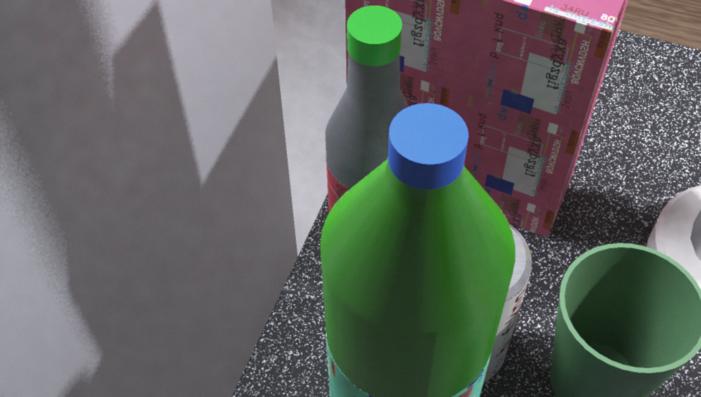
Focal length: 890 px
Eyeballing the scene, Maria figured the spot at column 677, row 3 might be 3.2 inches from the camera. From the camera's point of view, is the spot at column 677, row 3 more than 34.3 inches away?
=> yep
